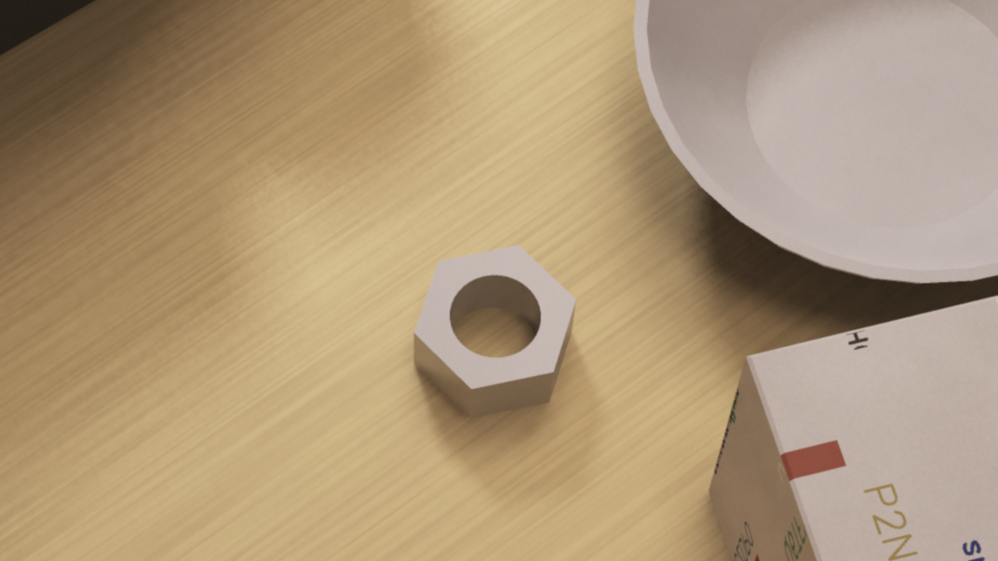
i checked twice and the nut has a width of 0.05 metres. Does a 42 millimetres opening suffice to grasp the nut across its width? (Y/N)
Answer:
N
